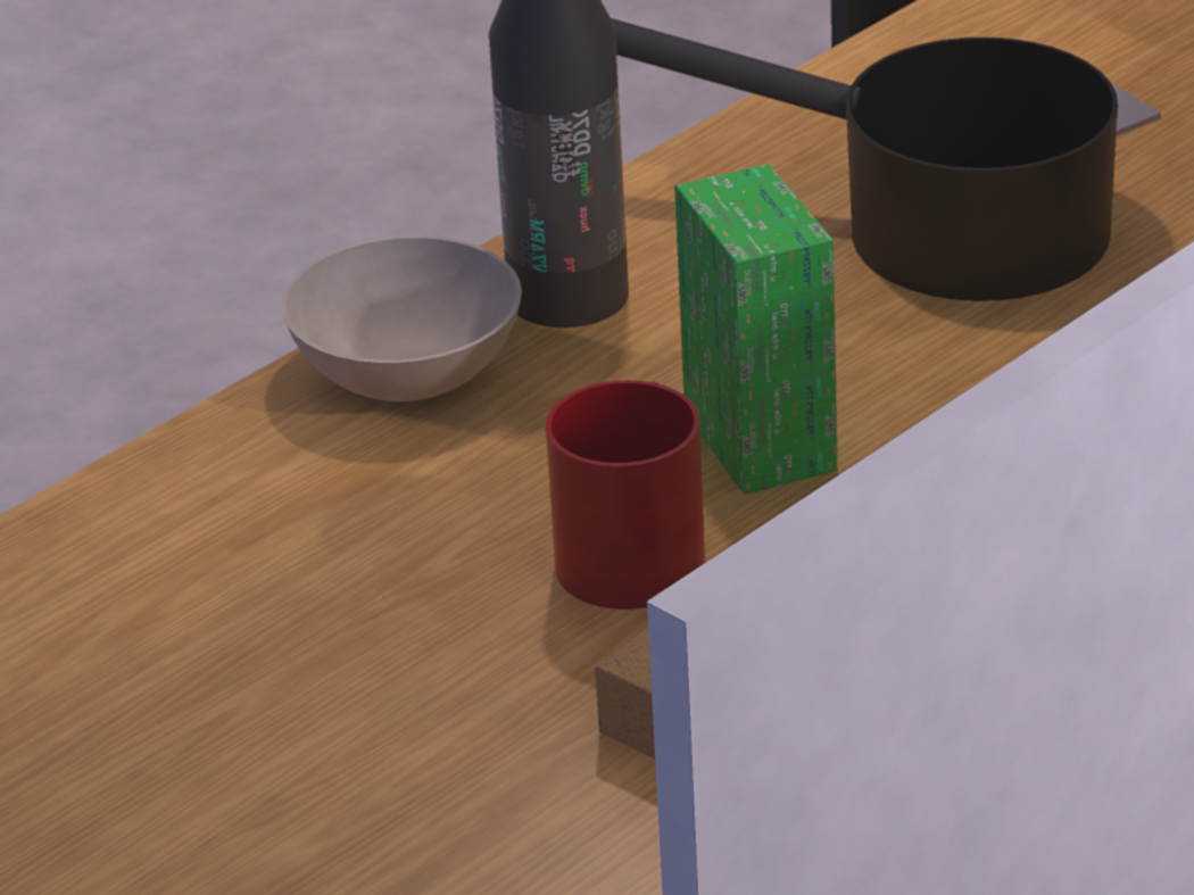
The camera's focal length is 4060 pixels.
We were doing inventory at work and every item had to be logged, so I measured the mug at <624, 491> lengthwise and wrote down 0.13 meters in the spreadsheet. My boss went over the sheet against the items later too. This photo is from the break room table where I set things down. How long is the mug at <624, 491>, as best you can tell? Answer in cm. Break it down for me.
Actual span = 13.0 cm (as stated)
No estimate is needed, so the answer is 13.0 cm.
